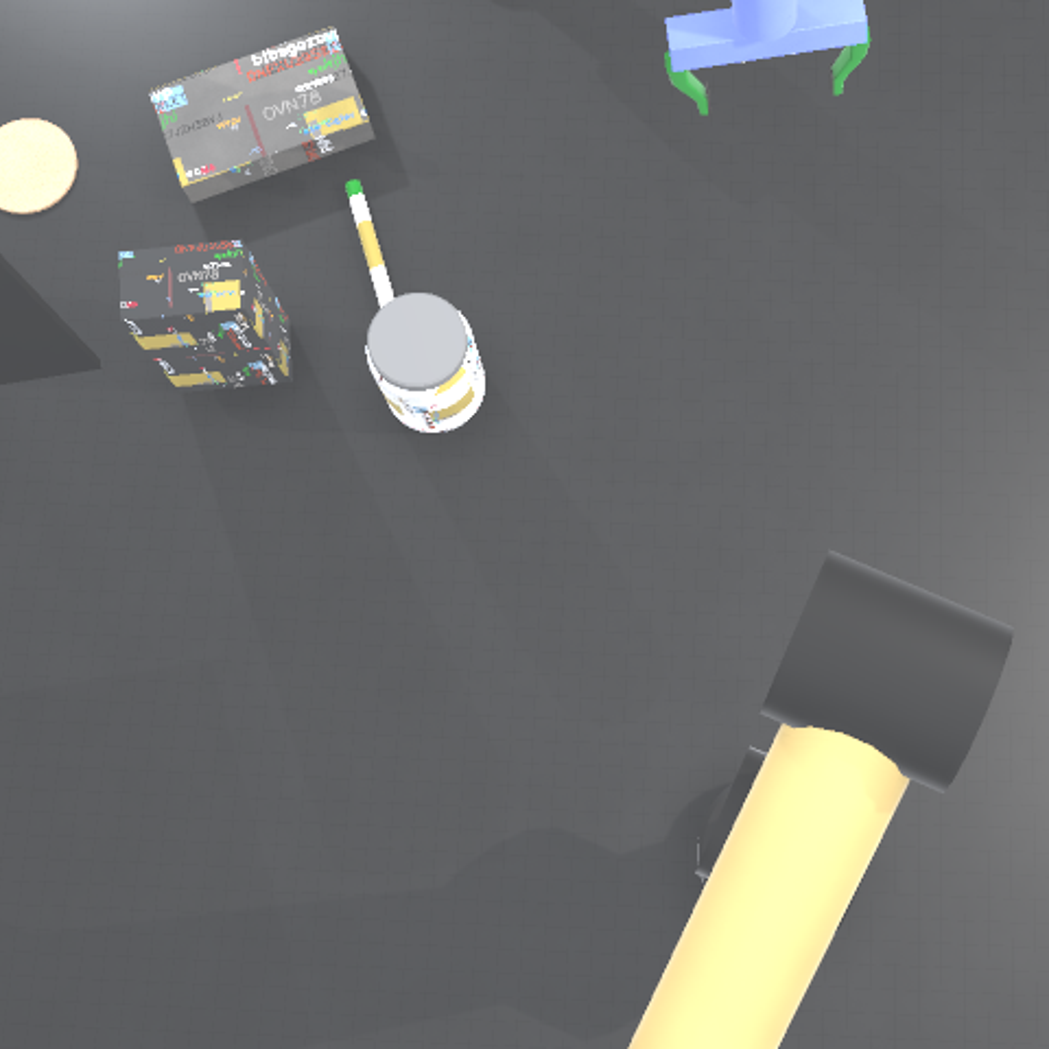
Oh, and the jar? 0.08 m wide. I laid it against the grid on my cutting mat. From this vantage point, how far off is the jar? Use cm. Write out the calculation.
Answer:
Actual size = 8.0 cm (as stated)
Edges: (379, 386), (473, 339)
Size in pixels = √((473 − 379)² + (386 − 339)²) = 105 px
Focal length ≈ 1770 px
Depth = focal length × actual size ÷ size in pixels = 1770 × 8.0 ÷ 105 = 134.9 cm
